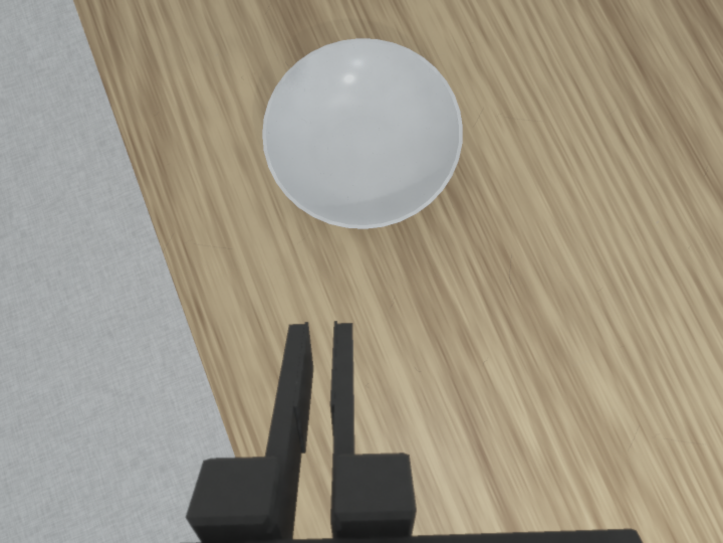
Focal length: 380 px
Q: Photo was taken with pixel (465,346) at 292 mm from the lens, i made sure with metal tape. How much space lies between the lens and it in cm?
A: The depth is 29.2 cm.
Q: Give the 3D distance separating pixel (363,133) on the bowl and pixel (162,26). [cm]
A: I get 20.2 cm.
